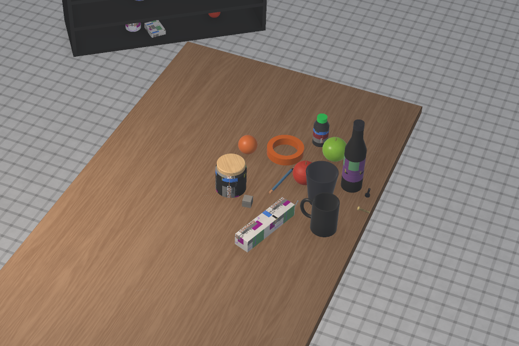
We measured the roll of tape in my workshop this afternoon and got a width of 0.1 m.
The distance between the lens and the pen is 2.8 m.
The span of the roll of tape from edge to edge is 0.1 m.
